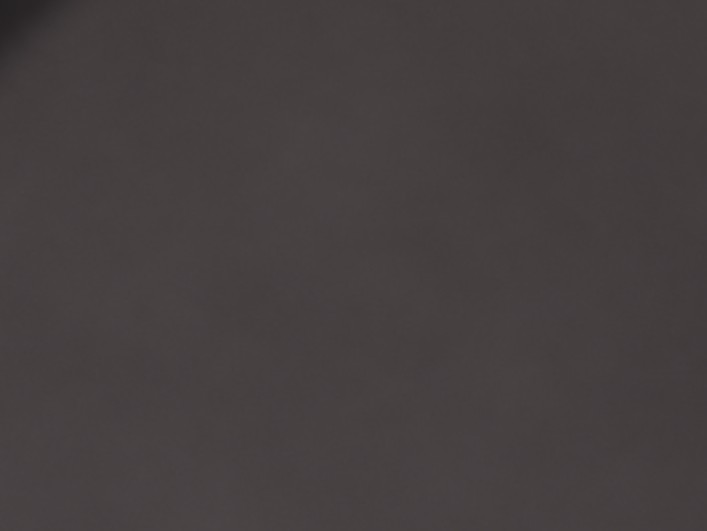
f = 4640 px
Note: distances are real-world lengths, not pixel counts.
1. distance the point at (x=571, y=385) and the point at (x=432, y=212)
Estimated: 5.5 cm.
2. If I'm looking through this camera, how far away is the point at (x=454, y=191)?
106.4 cm, roughly.
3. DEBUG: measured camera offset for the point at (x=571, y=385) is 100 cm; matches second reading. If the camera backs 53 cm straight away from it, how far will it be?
Going by the figure you gave, it's 153 cm.
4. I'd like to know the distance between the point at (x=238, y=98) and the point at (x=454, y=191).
Straight line: 5.4 cm.
